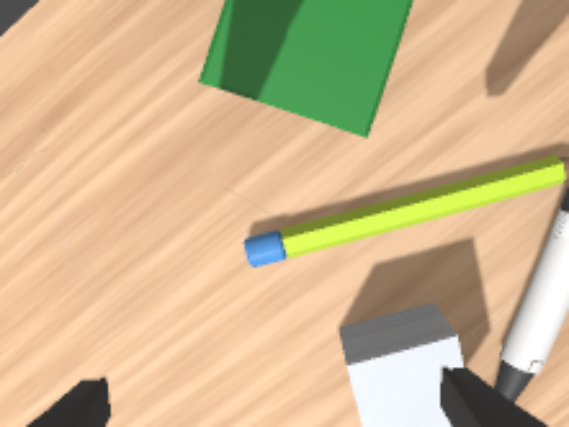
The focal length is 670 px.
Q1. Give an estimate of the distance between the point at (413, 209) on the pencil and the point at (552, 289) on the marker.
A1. 0.051 m

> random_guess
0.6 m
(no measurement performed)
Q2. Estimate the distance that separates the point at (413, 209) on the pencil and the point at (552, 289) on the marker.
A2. 0.051 m

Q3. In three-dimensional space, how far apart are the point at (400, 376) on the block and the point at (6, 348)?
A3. 0.132 m

